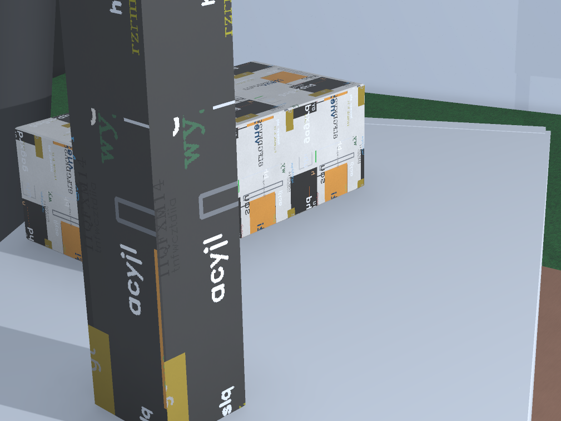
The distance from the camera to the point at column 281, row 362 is 480mm.
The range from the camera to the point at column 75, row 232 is 575mm.
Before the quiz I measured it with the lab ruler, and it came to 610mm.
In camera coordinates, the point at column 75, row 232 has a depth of 610mm.
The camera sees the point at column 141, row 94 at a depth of 399mm.
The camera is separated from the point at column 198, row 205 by 427mm.
